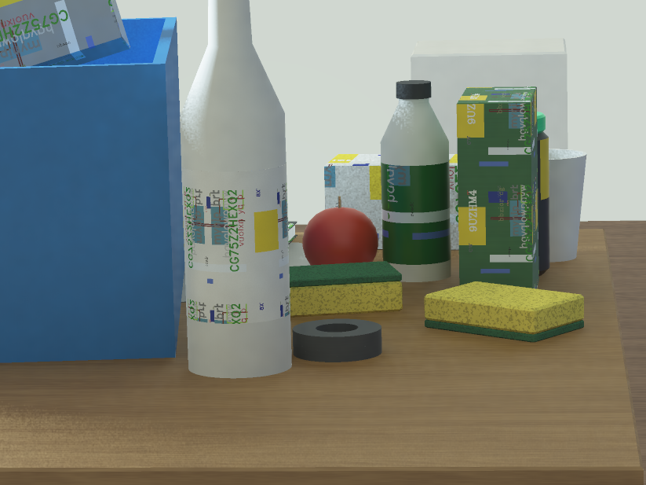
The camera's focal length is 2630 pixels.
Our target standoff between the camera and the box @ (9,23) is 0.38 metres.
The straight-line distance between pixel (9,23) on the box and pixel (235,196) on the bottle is 0.36 metres.
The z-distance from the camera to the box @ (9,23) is 2.13 metres.
